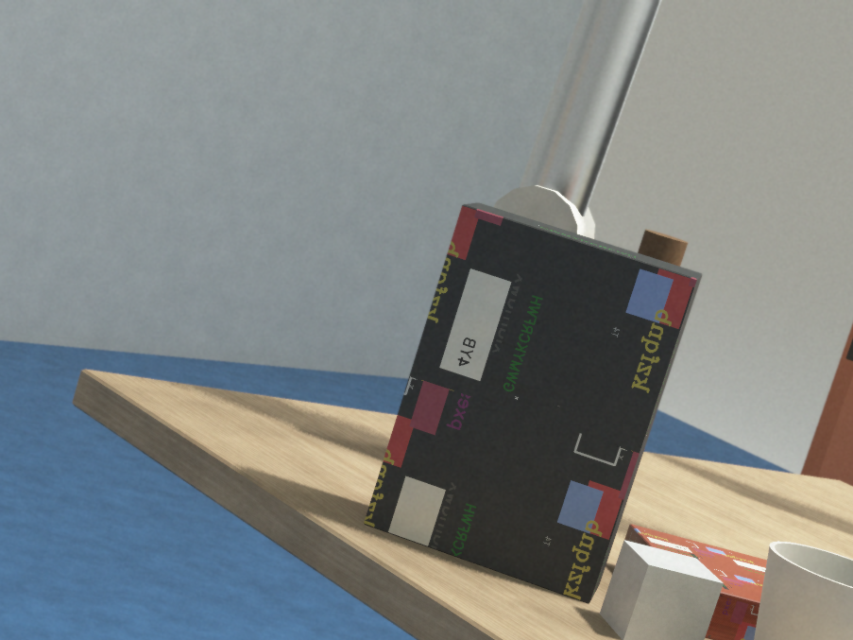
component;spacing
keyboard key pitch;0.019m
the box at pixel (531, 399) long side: 0.221m
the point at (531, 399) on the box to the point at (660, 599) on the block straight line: 0.153m
